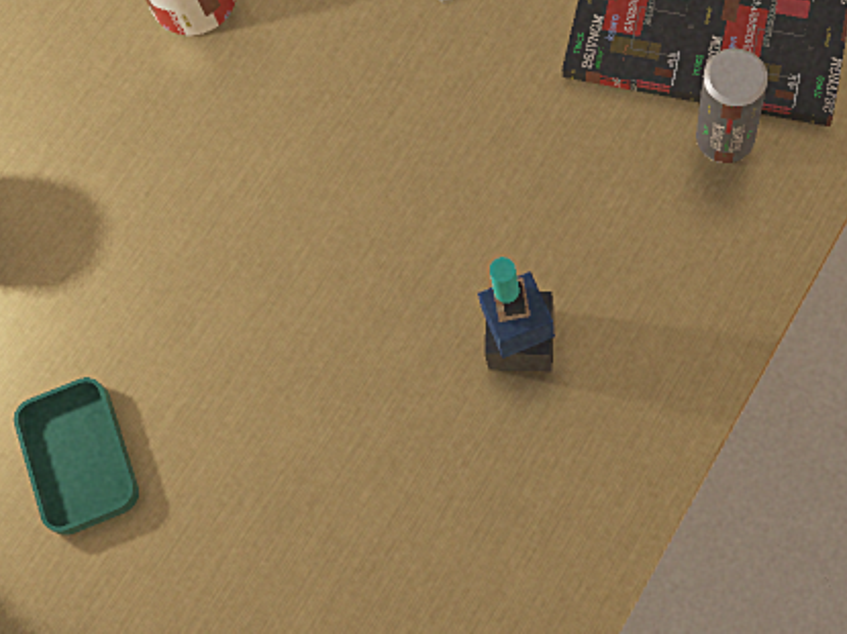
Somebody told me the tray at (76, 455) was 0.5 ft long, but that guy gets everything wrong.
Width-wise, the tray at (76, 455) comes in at 0.3 ft.
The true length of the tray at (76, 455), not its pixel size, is 0.4 ft.
